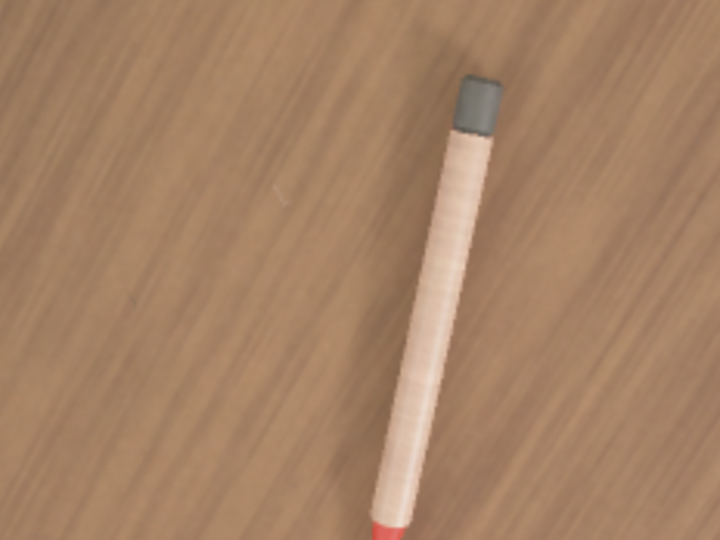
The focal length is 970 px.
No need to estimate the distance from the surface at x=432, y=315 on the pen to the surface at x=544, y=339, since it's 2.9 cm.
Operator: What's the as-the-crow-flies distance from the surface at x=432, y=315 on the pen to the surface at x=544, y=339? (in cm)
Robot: 2.9 cm.
